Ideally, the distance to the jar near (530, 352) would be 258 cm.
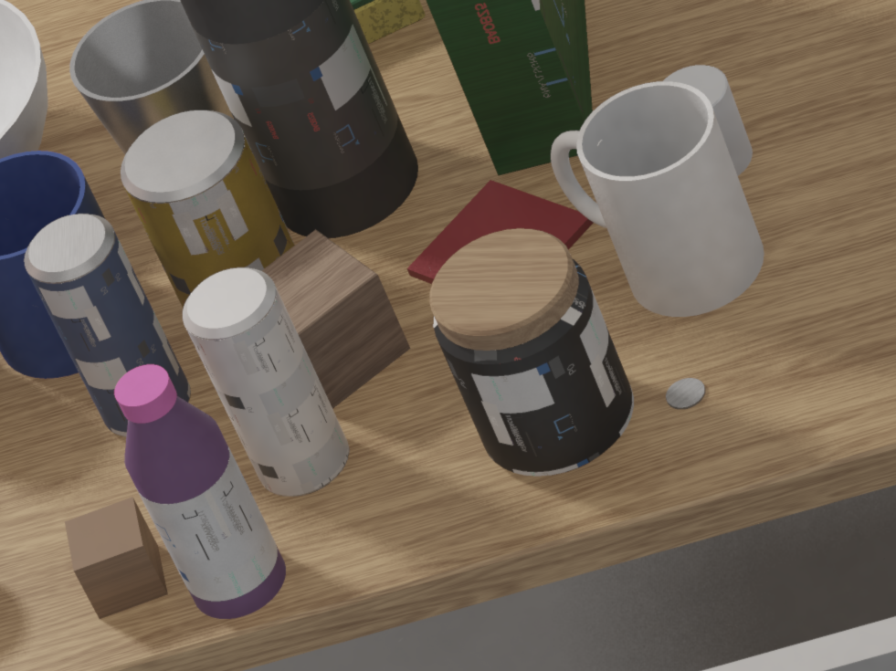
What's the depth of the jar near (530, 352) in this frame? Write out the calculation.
Actual span ~ 8.5 cm
Opposite edges: (457, 383), (604, 320)
Span in pixels = sqrt((604 - 457)**2 + (383 - 320)**2) = 160 px
Focal length ~ 4930 px
Depth = focal length * actual span / span in pixels = 4930 * 8.5 / 160 = 261.9 cm
